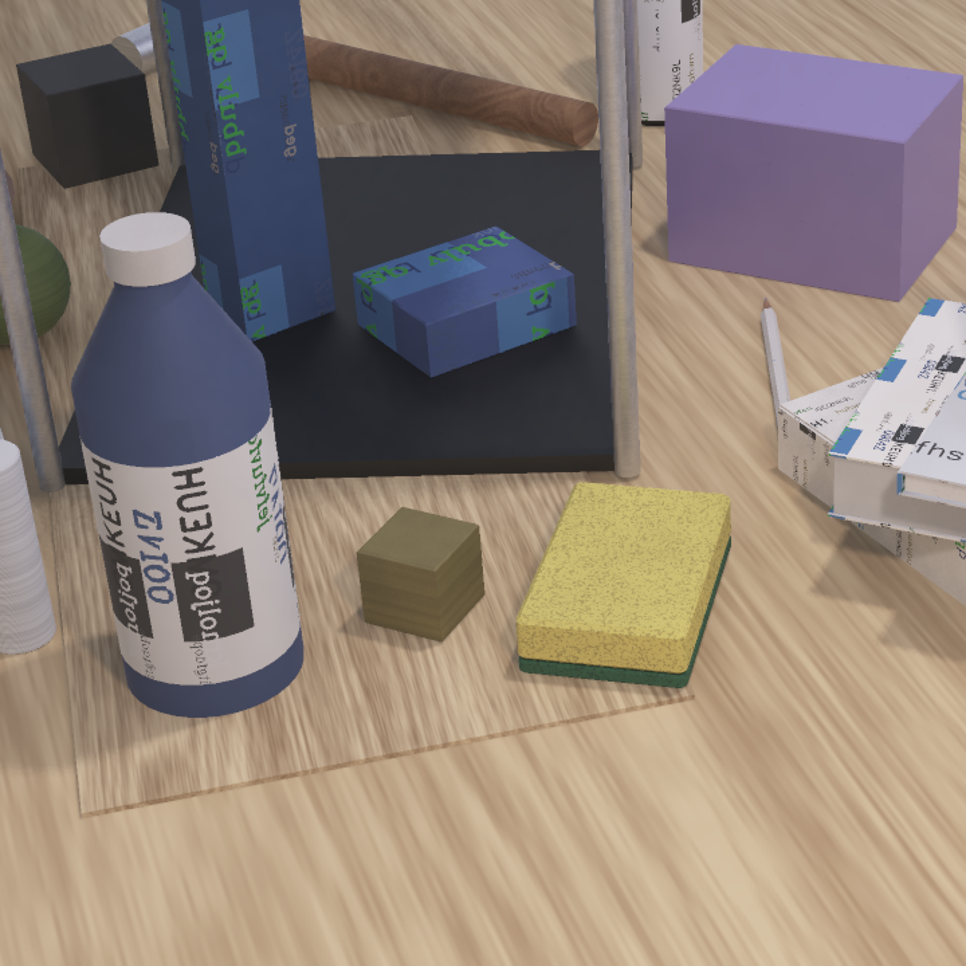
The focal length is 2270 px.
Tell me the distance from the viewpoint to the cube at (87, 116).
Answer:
1219 millimeters
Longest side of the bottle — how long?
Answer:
186 millimeters
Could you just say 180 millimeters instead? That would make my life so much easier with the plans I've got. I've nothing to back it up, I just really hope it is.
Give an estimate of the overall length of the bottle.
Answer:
186 millimeters
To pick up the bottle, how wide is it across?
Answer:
65 millimeters
